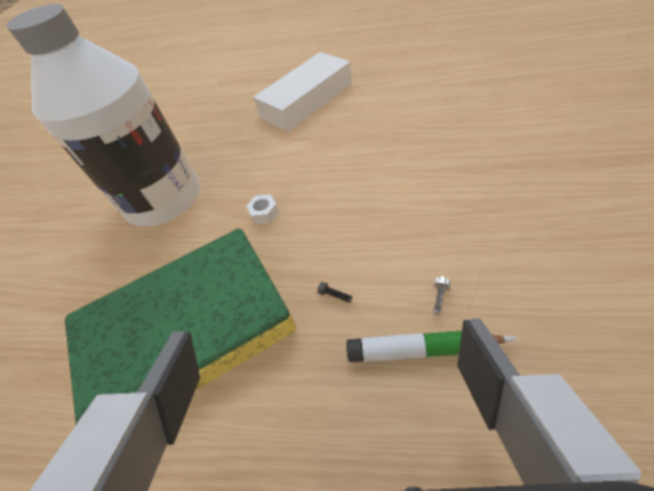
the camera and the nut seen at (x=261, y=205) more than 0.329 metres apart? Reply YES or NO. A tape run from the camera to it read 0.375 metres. YES
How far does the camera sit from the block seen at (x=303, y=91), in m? 0.446 metres
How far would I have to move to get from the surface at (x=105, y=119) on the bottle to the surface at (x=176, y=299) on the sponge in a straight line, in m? 0.154 metres
